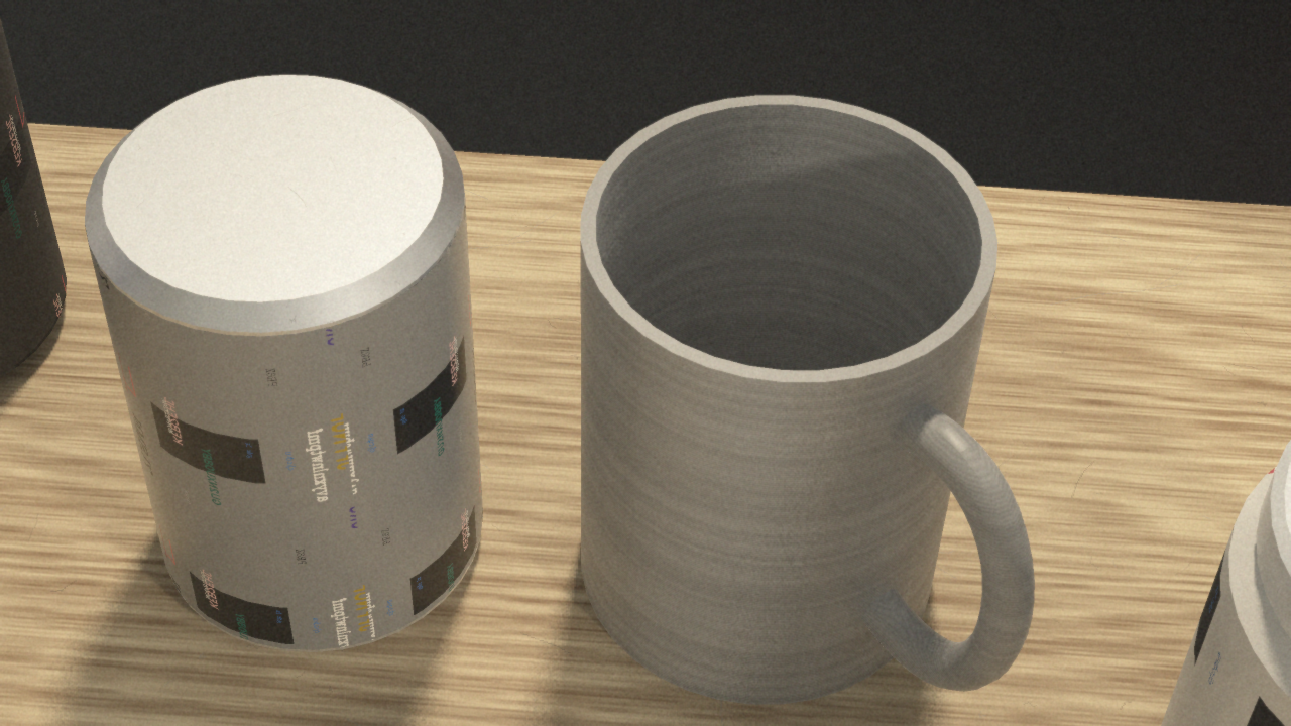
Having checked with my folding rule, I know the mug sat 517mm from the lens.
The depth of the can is 505mm.
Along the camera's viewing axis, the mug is 517mm out.
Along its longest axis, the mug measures 171mm.
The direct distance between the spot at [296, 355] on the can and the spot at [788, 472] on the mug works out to 124mm.
